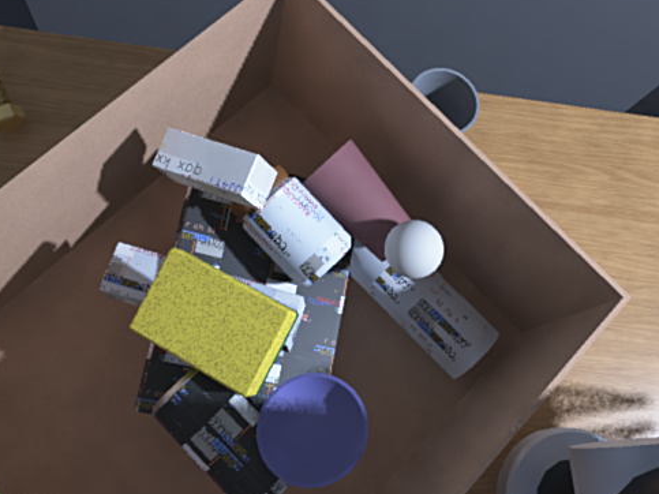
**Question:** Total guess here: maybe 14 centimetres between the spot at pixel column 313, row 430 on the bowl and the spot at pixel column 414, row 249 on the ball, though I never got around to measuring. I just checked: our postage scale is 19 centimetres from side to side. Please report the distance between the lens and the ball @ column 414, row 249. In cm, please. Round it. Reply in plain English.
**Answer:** The ball @ column 414, row 249 sits about 64 centimetres away.

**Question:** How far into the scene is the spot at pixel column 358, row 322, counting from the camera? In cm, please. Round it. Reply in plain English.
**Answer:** 80 centimetres from the camera.

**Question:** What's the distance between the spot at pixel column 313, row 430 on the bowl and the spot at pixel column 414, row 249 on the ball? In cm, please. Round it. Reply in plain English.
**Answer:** They're about 17 centimetres apart.

